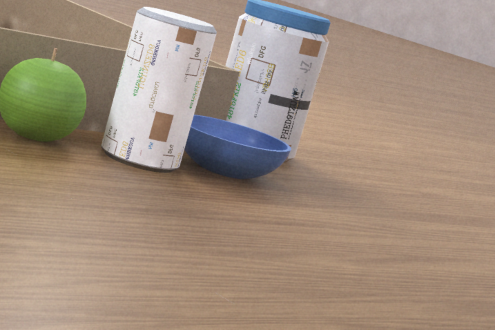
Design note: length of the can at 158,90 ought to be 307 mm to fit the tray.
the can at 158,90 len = 125 mm
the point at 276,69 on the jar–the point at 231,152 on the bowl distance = 155 mm
